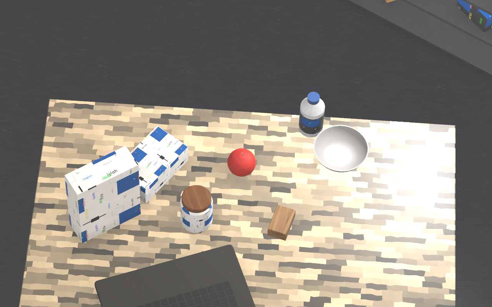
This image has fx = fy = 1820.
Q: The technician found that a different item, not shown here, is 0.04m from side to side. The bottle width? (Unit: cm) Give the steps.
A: Distance from the camera ≈ 444.4 cm
Endpoints: (300, 113), (323, 115)
Size in the image = √((323 - 300)² + (115 - 113)²) = 23 px
Actual size = distance from the camera · size in the image / focal length = 444.4 · 23 / 1820 = 5.6 cm
